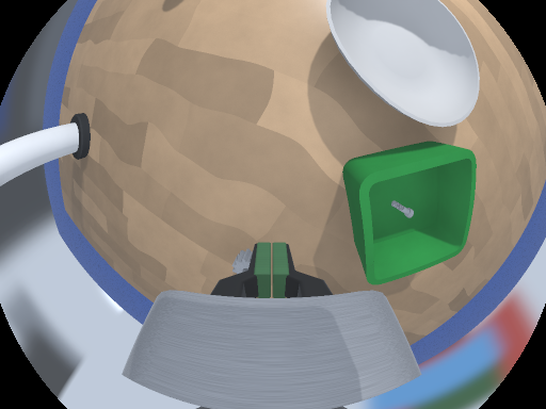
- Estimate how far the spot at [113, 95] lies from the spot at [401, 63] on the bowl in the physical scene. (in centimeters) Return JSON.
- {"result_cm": 35.3}
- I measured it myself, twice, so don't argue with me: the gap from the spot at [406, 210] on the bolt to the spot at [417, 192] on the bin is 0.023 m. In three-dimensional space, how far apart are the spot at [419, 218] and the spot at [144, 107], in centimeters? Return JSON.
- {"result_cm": 33.7}
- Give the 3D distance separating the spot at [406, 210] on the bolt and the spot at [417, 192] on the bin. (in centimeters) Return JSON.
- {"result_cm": 2.3}
